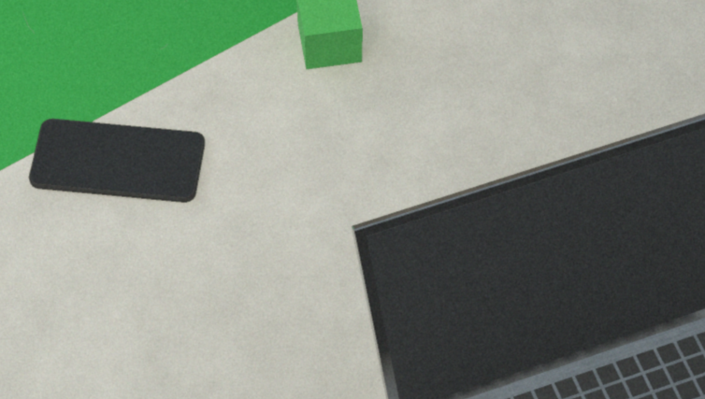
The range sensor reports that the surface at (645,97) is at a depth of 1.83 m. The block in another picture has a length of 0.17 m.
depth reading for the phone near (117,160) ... 1.78 m
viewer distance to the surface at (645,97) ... 1.83 m
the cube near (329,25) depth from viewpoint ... 1.81 m
